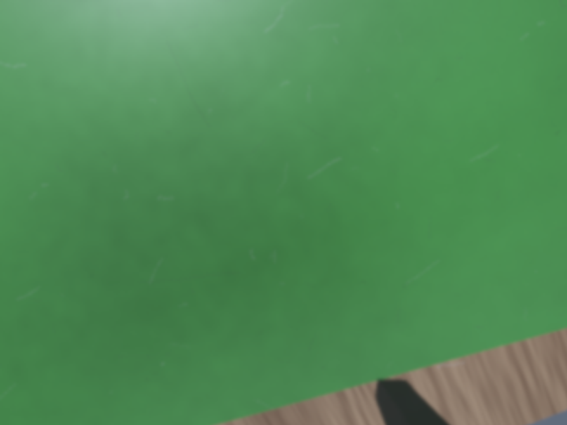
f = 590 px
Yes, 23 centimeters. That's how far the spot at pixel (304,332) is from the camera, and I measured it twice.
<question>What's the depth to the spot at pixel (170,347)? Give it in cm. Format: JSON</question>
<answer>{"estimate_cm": 22}</answer>
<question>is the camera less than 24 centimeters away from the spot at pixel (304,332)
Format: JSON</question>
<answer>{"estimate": true}</answer>
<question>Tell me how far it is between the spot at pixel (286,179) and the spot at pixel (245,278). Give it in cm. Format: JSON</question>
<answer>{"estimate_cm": 4}</answer>
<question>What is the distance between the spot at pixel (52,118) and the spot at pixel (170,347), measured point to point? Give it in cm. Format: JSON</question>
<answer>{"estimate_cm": 10}</answer>
